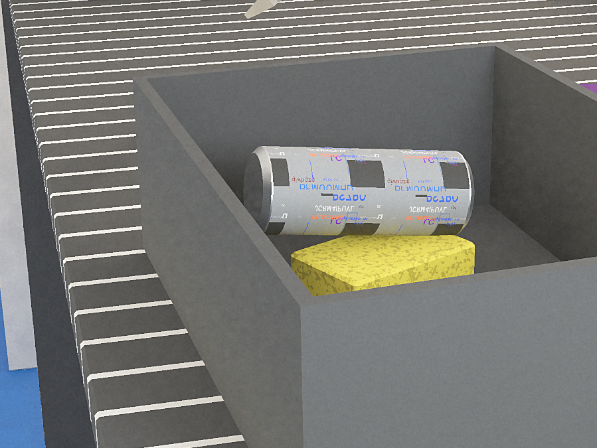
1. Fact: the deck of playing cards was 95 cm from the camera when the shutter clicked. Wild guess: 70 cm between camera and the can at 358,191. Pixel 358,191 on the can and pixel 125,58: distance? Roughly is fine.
About 67 cm, straight-line.
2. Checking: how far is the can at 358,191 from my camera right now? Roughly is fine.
Looks like 82 cm.
